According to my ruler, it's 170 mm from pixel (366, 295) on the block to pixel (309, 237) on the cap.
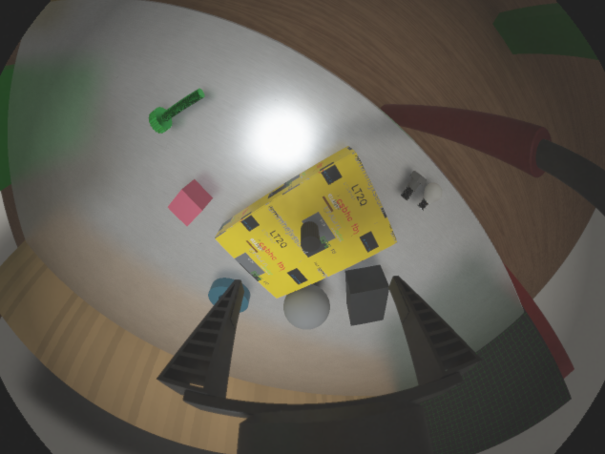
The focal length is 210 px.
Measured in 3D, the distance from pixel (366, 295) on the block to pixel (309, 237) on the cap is 170 mm.
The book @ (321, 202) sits 265 mm from the camera.
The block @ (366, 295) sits 337 mm from the camera.
